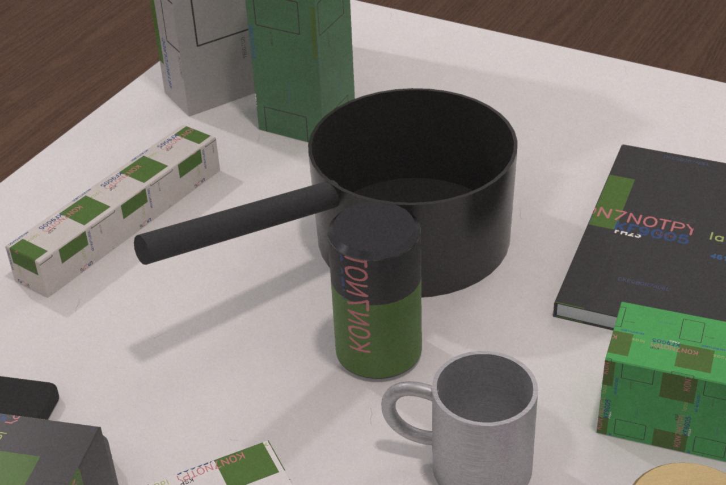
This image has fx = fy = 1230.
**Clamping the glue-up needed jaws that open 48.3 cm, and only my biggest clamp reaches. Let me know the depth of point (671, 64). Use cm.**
246.3 cm

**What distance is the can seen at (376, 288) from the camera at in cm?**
86 cm

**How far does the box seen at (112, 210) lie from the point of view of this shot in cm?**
103.8 cm

